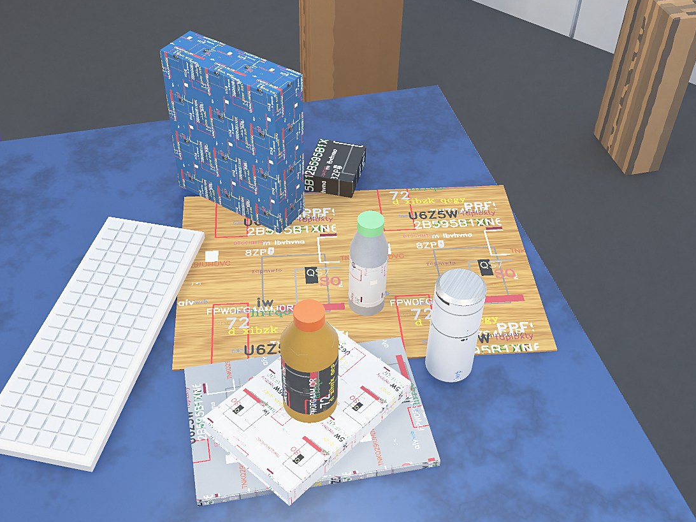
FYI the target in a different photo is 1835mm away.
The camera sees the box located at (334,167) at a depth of 1212mm.
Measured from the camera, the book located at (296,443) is 886mm away.
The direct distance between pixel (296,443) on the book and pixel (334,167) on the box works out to 452mm.
